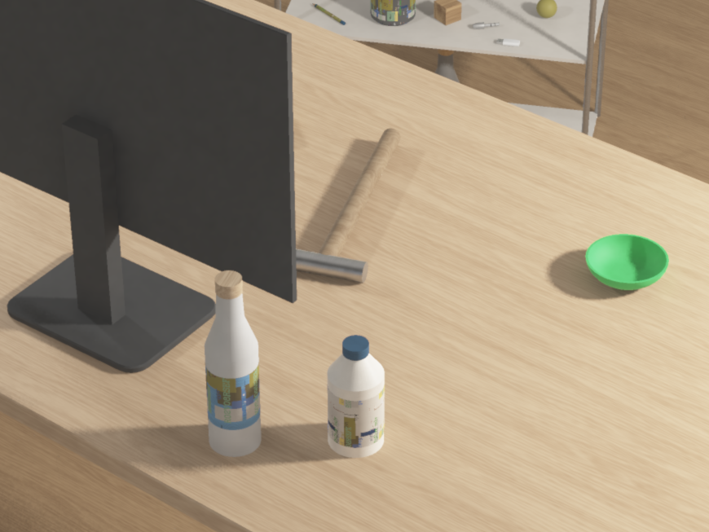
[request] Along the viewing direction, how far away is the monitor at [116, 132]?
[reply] 2.76 meters
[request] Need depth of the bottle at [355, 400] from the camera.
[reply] 2.67 meters
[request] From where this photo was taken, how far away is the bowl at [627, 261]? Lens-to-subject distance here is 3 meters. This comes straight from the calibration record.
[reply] 3 meters
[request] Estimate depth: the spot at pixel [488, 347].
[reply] 2.87 meters
